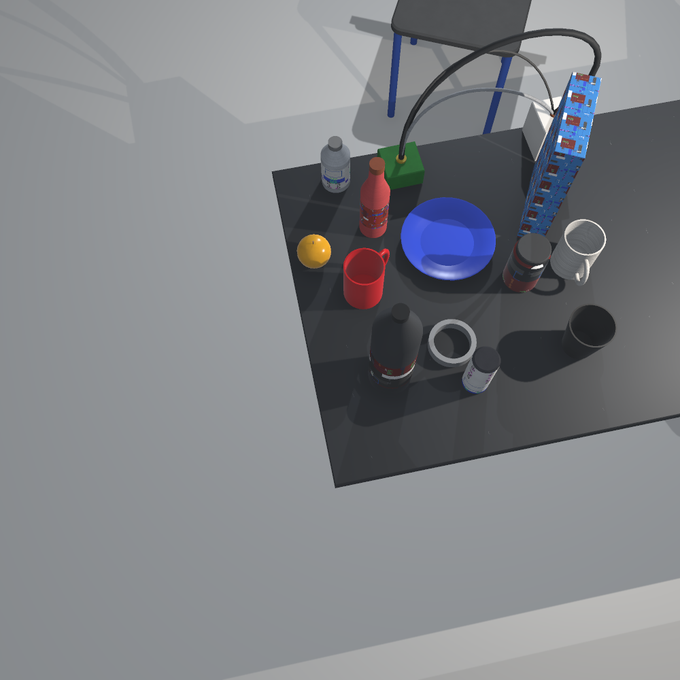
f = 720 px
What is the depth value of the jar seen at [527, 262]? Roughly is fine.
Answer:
I'd say 5ft.
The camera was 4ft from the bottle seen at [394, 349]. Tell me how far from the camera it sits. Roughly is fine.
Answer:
Using the given value, 4ft.
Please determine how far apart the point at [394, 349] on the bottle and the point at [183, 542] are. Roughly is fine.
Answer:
I get 4ft.
